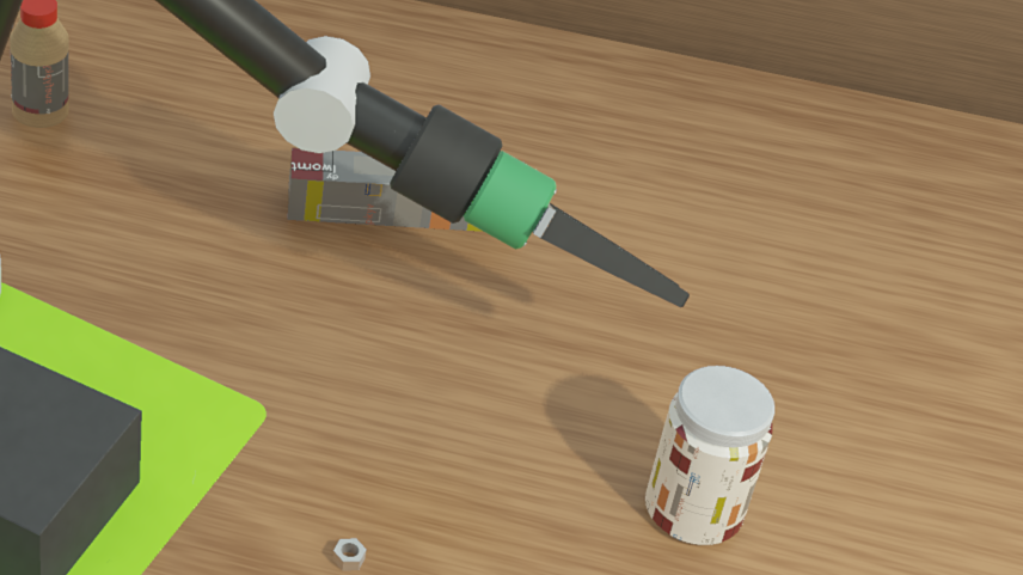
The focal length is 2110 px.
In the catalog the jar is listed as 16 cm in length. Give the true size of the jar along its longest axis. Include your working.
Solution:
Physical size = 16.0 cm, as given
There's nothing to calculate: the length is 16.0 cm.
